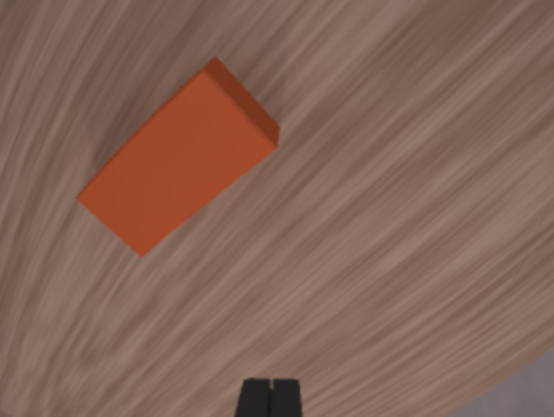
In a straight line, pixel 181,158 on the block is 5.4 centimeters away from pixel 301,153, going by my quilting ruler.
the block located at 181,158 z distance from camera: 17.2 centimeters
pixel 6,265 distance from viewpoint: 24.1 centimeters
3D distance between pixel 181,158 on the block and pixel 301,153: 5.4 centimeters
